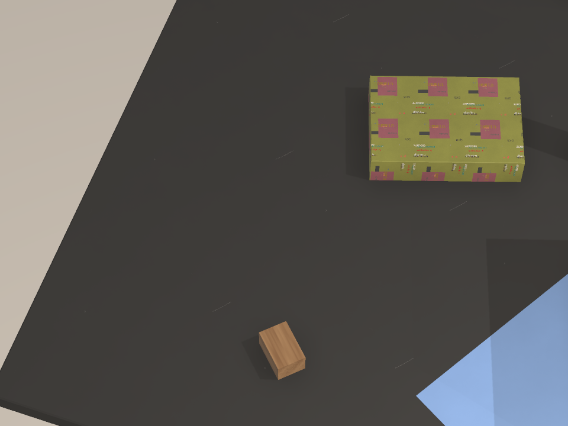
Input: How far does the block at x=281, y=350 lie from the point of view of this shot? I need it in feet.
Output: Around 6.9 ft
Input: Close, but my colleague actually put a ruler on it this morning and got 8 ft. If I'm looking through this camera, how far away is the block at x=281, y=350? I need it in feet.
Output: 8 ft
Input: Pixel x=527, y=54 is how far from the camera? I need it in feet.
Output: Around 9 ft
